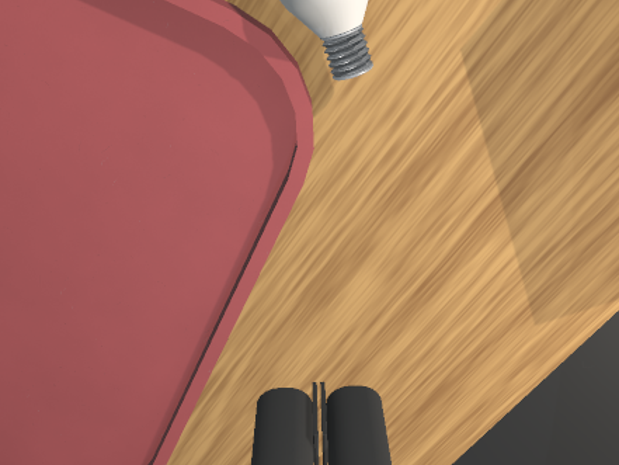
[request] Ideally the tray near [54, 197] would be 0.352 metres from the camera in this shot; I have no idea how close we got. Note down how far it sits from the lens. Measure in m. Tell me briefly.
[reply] The camera depth at the tray near [54, 197] is 0.263 metres.
